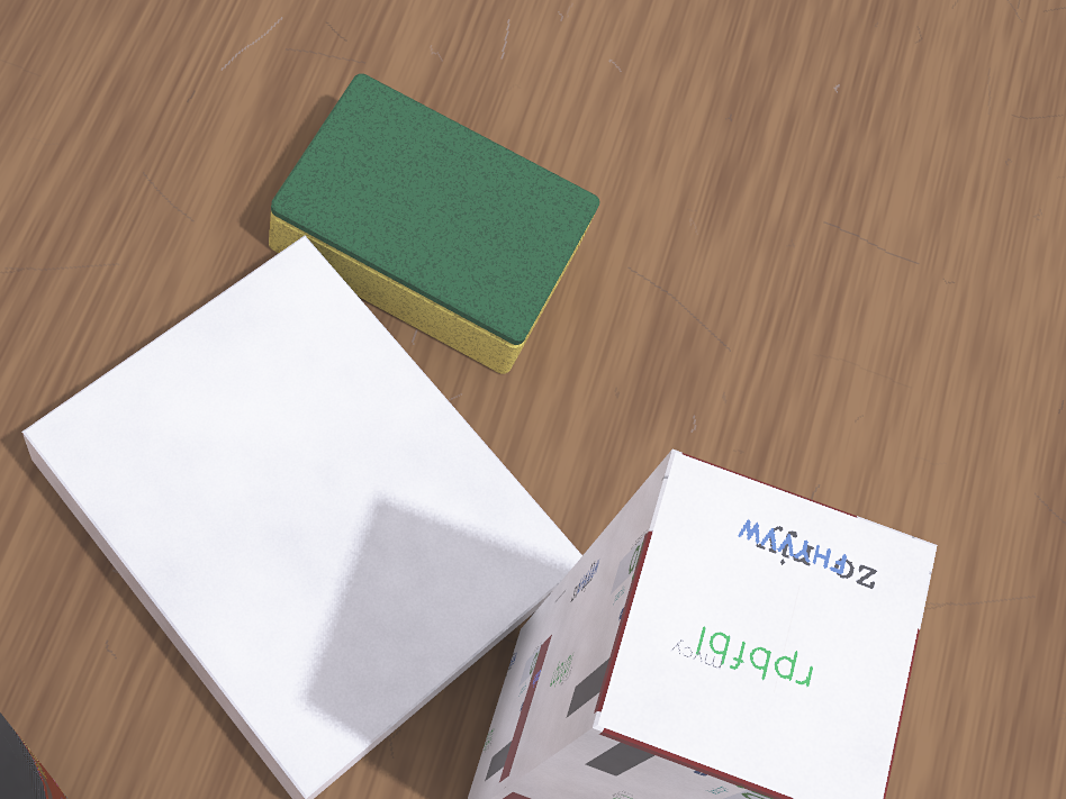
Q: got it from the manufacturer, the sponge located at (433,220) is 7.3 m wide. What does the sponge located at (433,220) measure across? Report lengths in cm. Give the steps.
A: 7.3 m can't be right, so I'll go by the picture.
Distance from the camera ≈ 58.2 cm
Edge pixels: (380, 307), (475, 132)
Apparent span = √((475 − 380)² + (307 − 132)²) = 199 px
Focal length ≈ 1590 px
Actual span = distance from the camera × apparent span ÷ focal length = 58.2 × 199 ÷ 1590 = 7.3 cm
